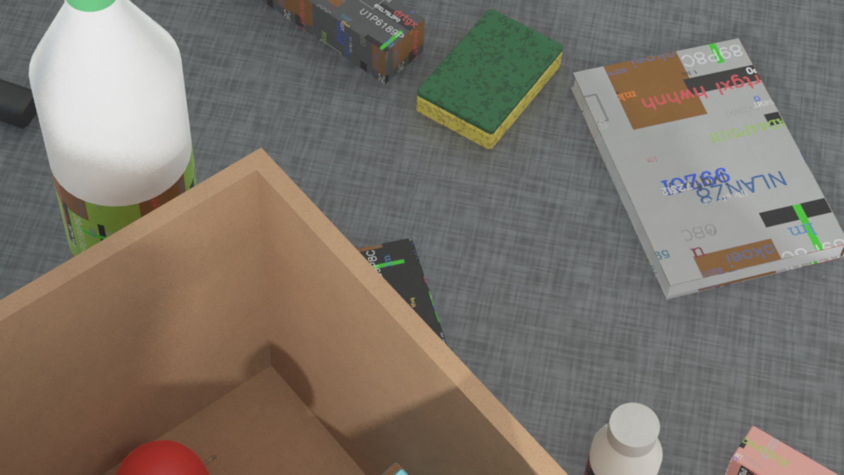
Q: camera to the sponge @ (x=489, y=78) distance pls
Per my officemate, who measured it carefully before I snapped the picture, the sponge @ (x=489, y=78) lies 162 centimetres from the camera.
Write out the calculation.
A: Distance = 162.0 cm (from the question)
So the depth is 162.0 cm.
